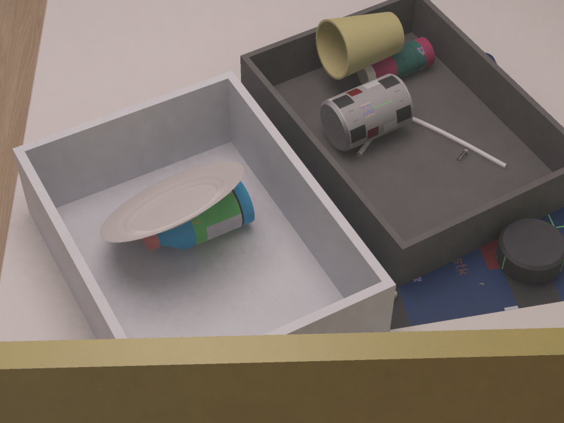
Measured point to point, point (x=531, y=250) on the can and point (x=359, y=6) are 0.55 m apart.
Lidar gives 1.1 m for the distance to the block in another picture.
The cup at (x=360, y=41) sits 1.5 m from the camera.
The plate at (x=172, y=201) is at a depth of 1.37 m.
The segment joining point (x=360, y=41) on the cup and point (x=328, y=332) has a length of 0.47 m.
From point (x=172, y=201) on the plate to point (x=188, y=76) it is 0.31 m.
